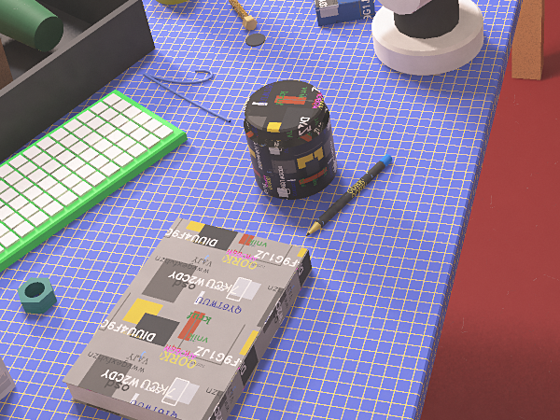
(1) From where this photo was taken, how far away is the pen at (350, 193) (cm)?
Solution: 114.1 cm
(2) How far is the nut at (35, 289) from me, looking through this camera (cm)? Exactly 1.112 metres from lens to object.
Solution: 111.2 cm
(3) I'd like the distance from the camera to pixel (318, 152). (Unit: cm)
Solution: 112.1 cm
